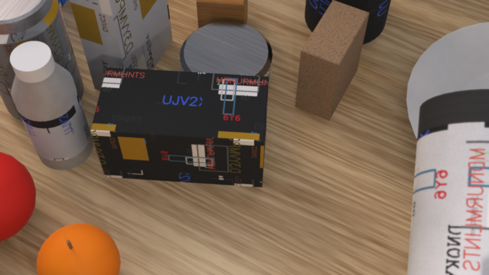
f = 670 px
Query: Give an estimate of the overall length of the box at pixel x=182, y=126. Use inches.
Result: 5.3
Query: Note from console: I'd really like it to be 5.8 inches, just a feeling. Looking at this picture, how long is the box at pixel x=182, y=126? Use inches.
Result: 5.3
